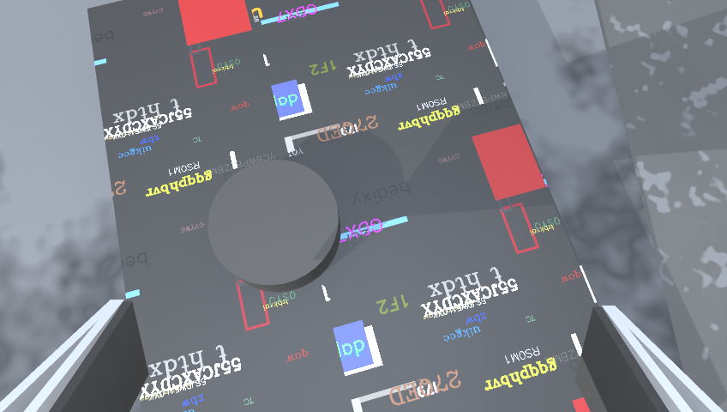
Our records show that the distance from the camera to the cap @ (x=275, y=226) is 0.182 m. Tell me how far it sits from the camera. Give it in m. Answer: 0.182 m
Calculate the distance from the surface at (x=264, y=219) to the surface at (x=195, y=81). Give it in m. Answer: About 0.075 m
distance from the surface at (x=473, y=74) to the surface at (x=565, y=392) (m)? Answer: About 0.125 m
